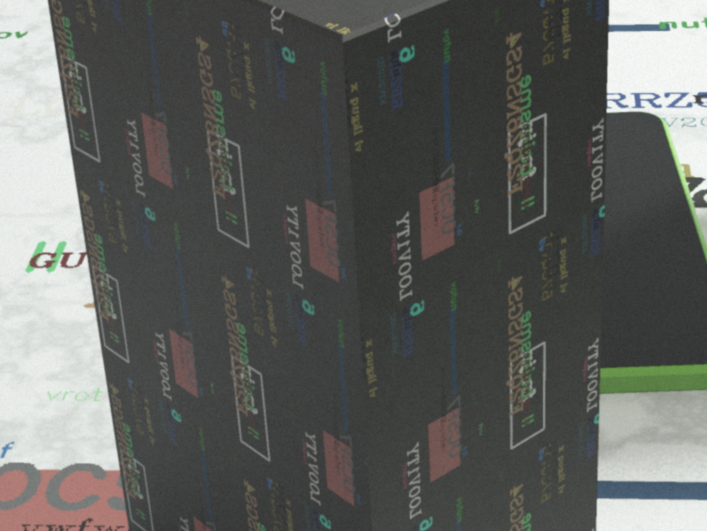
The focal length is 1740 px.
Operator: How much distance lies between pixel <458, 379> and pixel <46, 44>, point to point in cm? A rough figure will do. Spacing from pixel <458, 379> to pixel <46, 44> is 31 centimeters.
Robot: 31 centimeters
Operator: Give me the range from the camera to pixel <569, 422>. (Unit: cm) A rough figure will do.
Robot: 28 centimeters
